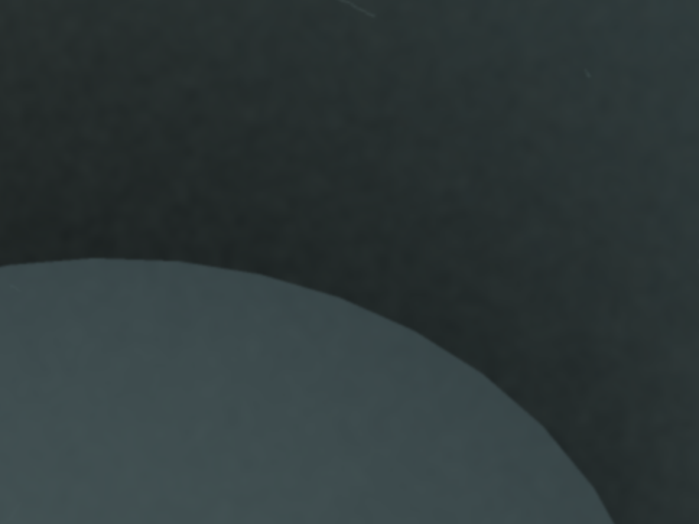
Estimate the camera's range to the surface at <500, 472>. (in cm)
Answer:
34 cm.
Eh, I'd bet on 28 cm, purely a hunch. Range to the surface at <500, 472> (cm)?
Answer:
34 cm.
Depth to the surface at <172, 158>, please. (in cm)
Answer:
36 cm.
